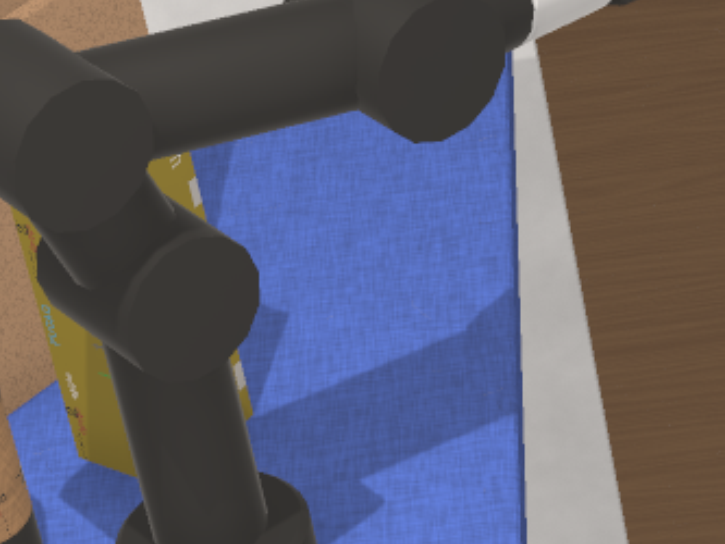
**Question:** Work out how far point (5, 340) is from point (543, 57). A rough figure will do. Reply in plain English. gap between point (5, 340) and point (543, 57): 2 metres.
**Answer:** The 3D distance between point (5, 340) and point (543, 57) comes to 2 metres.

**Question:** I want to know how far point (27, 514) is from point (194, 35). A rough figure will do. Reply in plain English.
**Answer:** The 3D distance between point (27, 514) and point (194, 35) comes to 0.3 metres.

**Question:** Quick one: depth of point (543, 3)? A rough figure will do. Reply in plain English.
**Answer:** The depth of point (543, 3) is 2.3 metres.

